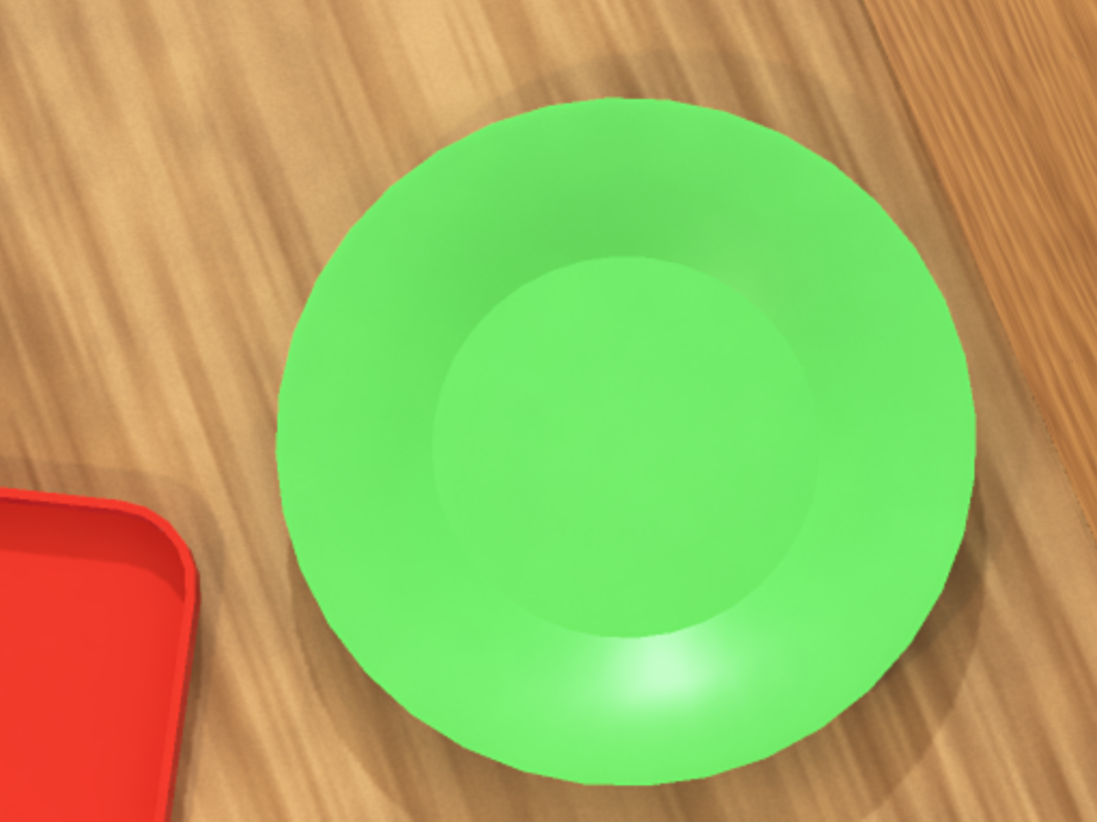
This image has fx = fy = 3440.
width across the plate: 162 mm.
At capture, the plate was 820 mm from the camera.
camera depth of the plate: 820 mm.
